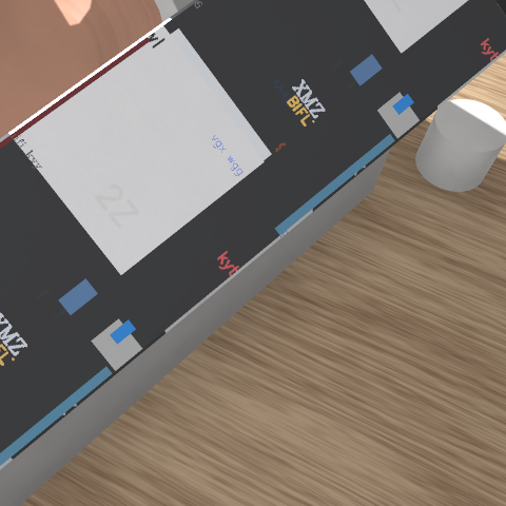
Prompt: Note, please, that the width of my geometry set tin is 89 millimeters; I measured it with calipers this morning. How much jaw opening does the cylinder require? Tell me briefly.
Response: I'd say 41 millimeters.

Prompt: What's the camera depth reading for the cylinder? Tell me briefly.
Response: Somewhere near 374 millimeters.

